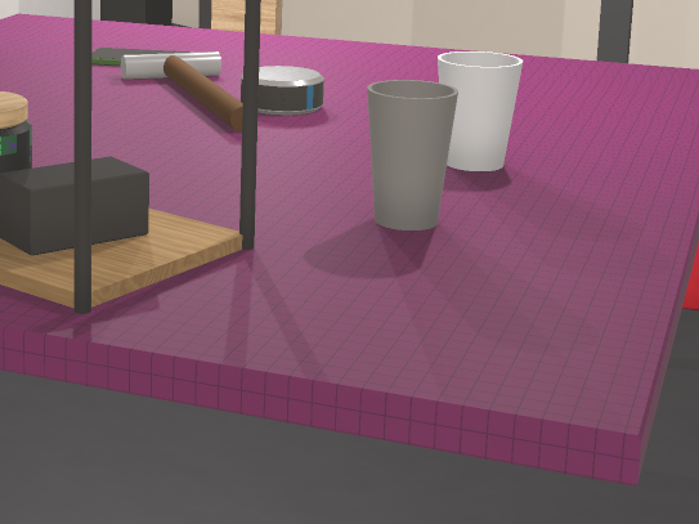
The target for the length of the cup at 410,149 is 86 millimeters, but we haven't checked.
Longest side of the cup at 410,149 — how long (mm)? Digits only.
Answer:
120
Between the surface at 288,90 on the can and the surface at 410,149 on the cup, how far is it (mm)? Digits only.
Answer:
393
